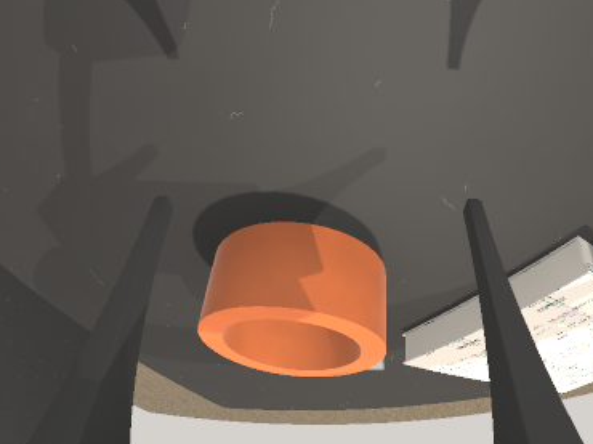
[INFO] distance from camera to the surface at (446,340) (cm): 27.4
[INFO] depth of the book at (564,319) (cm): 23.3
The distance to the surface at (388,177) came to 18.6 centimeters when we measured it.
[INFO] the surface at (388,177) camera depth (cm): 18.6
